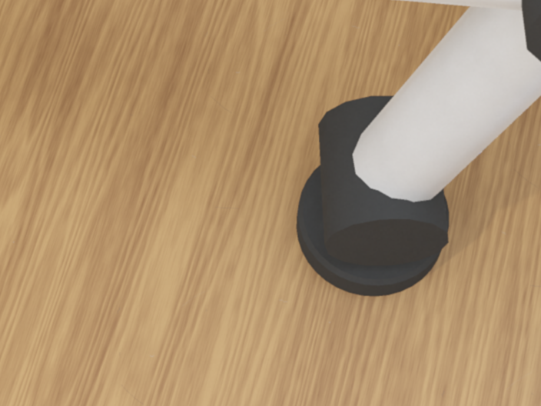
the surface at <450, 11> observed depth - 1303 millimetres
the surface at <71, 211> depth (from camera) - 1205 millimetres
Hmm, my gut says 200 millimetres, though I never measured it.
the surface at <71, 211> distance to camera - 1205 millimetres
